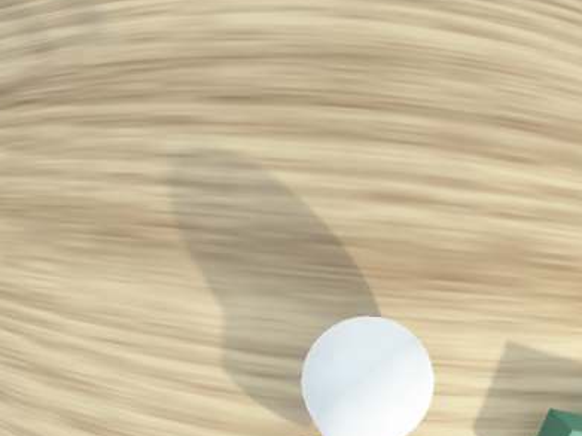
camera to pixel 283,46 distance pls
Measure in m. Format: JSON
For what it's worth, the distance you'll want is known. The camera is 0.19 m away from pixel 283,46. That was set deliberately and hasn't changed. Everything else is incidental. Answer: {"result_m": 0.19}
